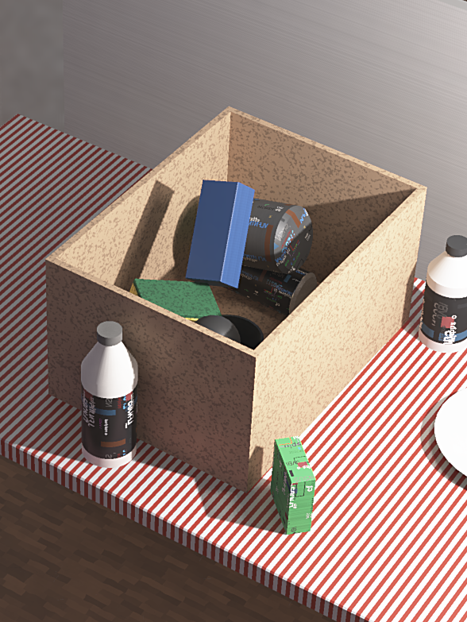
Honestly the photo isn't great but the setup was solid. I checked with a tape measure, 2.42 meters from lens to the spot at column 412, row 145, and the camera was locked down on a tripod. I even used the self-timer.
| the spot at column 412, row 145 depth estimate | 2.42 meters |
